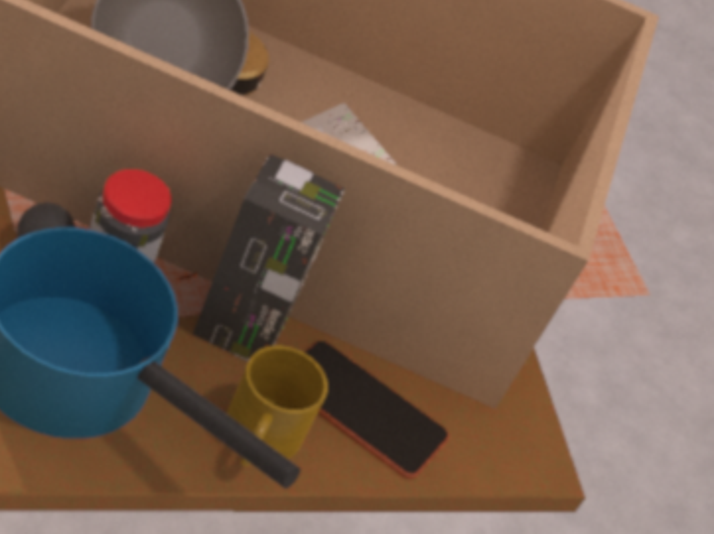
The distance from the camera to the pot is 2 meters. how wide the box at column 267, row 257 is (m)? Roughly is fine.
0.1 meters
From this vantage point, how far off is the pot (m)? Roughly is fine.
That's 2 meters.
